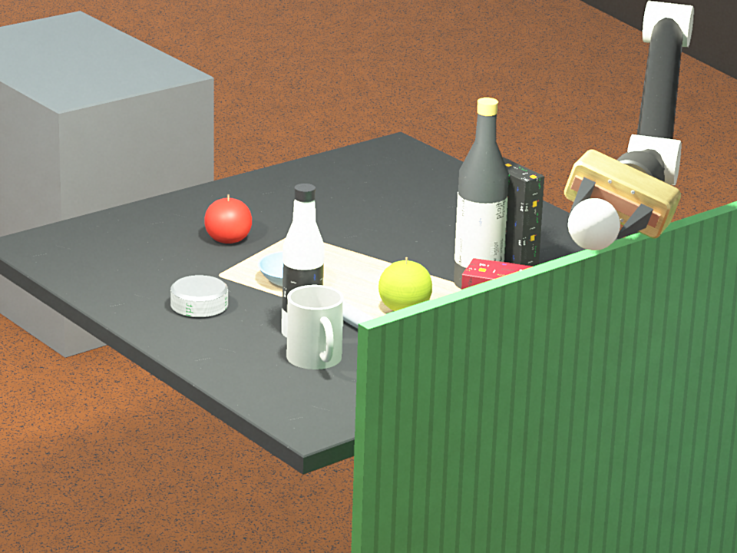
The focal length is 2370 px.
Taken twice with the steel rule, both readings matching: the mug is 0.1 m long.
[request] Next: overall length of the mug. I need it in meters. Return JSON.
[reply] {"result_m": 0.1}
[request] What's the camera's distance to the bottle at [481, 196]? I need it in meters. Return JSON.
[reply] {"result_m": 2.89}
